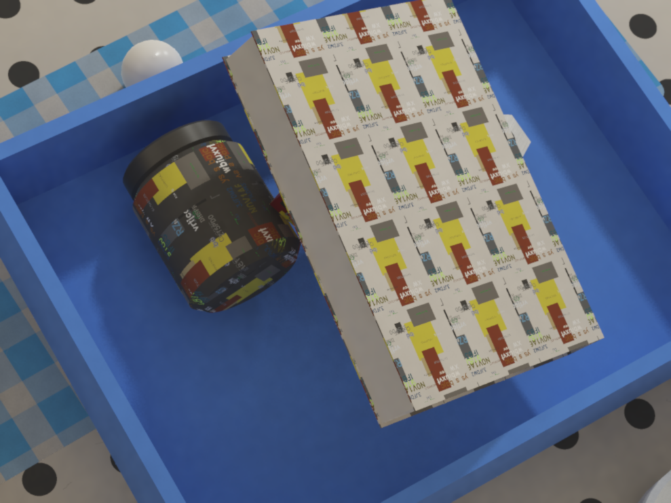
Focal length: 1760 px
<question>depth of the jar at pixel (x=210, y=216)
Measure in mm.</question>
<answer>About 1021 millimeters.</answer>
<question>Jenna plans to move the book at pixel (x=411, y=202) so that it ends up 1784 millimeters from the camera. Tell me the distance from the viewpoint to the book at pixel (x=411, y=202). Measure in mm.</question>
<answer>About 993 millimeters.</answer>
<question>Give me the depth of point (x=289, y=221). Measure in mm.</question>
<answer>About 1041 millimeters.</answer>
